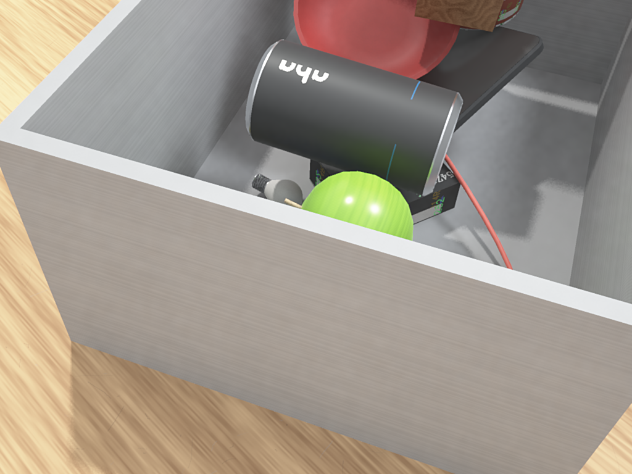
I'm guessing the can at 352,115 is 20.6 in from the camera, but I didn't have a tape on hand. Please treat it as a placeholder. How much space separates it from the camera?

I'd say 16.7 in.

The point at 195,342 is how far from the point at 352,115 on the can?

Close to 6.2 in.

